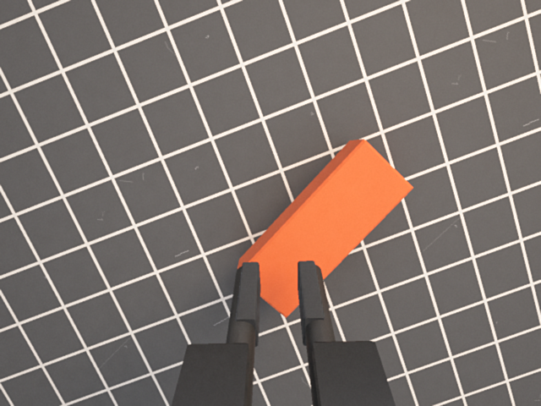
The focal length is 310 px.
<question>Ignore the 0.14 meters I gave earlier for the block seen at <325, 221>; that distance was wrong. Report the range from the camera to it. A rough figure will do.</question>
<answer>0.17 meters.</answer>
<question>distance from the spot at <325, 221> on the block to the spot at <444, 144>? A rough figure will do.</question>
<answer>0.1 meters.</answer>
